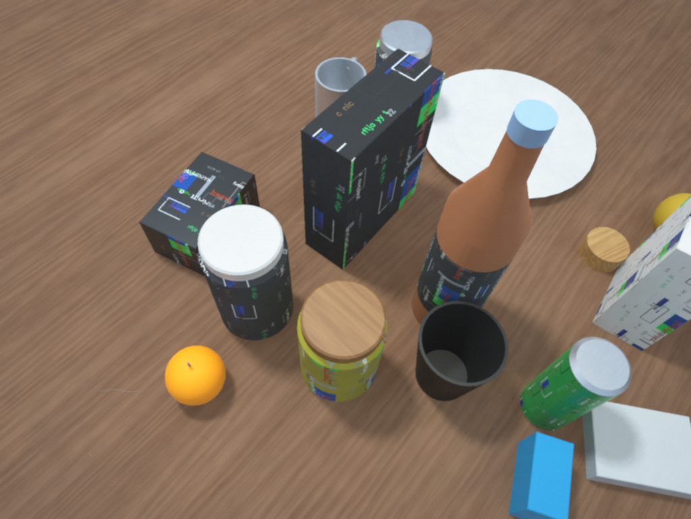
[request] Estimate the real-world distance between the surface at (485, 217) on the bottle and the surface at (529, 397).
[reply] 220 millimeters
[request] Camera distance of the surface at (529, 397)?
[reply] 518 millimeters
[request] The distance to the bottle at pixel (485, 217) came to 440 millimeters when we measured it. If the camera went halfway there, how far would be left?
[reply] 220 millimeters
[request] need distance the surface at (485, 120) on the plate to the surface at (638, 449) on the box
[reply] 519 millimeters
